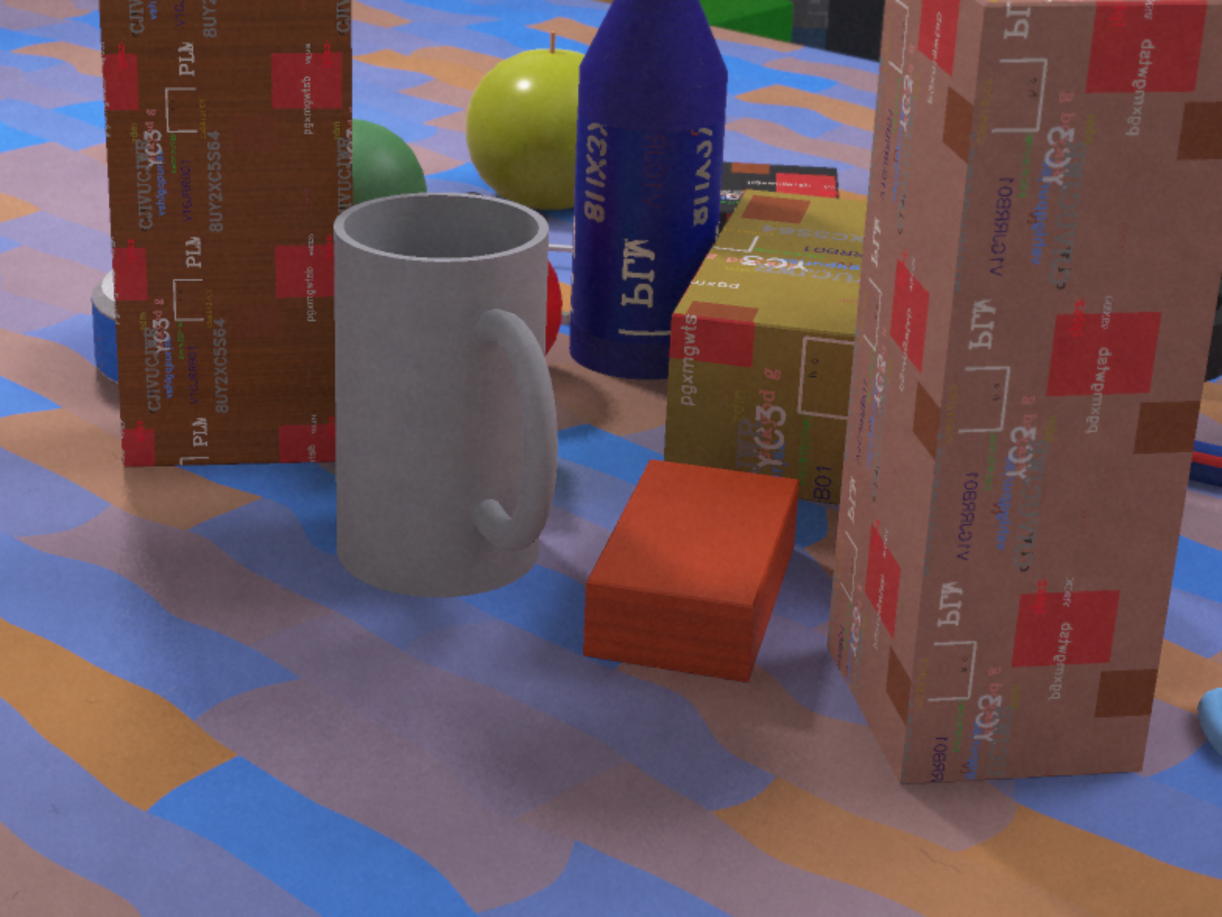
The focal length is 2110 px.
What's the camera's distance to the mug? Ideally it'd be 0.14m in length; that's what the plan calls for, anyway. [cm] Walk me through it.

Actual size ~ 12.9 cm
Endpoints: (444, 192), (448, 596)
Apparent size = sqrt((448 - 444)**2 + (596 - 192)**2) = 404 px
Distance from the camera = focal length * actual size / apparent size = 2110 * 12.9 / 404 = 67.4 cm
